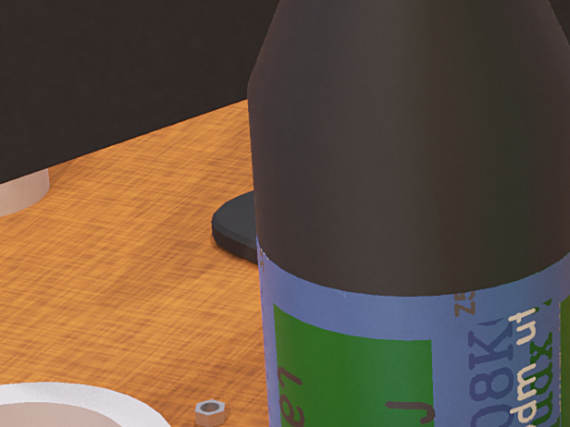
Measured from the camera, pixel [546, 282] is 479 millimeters away.
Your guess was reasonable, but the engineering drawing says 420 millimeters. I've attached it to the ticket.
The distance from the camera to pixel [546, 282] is 420 millimeters.
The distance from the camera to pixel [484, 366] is 419 millimeters.
